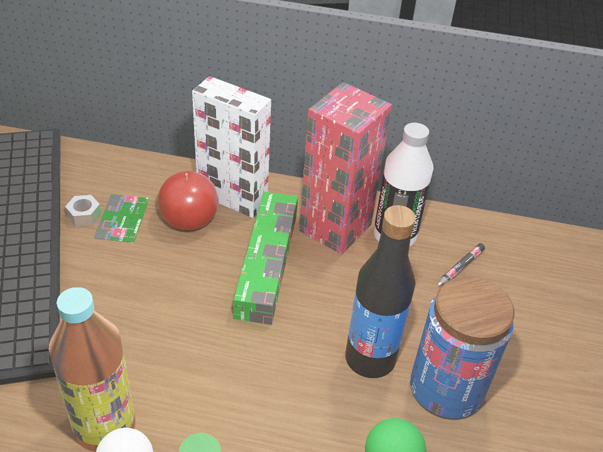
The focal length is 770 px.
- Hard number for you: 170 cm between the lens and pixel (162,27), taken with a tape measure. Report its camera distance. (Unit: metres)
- 1.7 m, going by the figure you gave.
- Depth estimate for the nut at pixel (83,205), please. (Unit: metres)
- The camera is 1.332 m from the nut at pixel (83,205).
